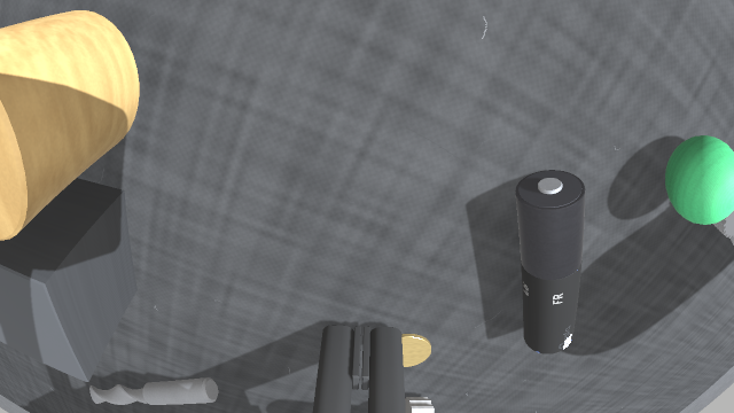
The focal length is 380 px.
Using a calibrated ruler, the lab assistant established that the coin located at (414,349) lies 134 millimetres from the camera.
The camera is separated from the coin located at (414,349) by 134 millimetres.
